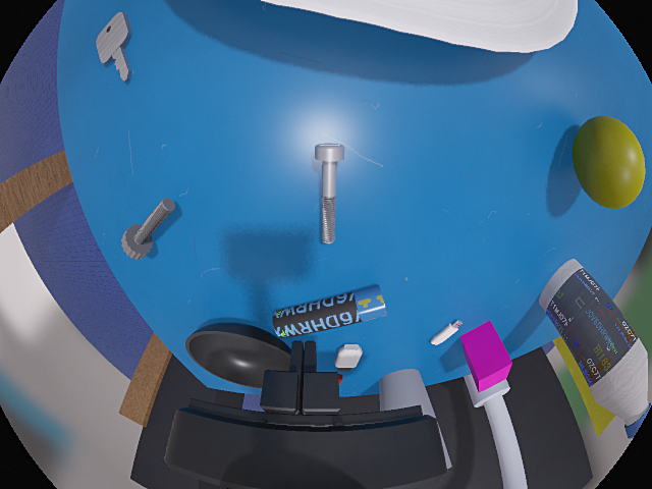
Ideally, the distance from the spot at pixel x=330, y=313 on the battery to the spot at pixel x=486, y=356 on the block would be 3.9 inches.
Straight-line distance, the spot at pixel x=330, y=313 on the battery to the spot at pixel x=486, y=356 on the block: 5.7 inches.
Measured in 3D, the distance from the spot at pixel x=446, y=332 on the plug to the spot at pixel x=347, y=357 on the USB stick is 3.2 inches.
